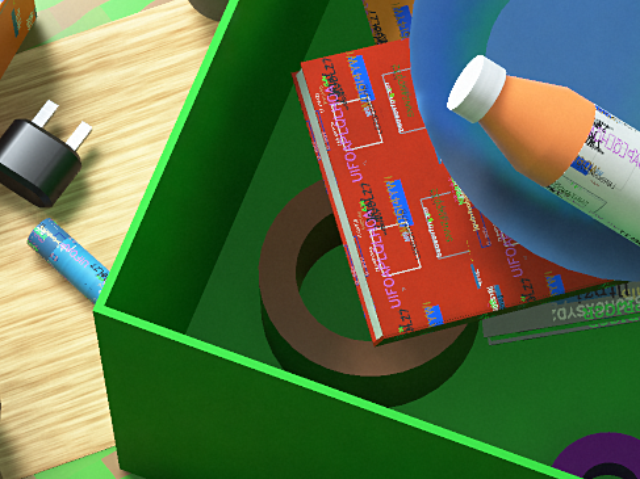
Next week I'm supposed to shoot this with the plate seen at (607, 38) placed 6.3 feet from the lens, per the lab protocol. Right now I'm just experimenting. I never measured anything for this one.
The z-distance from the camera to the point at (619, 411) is 7.5 feet.
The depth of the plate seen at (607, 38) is 7.2 feet.
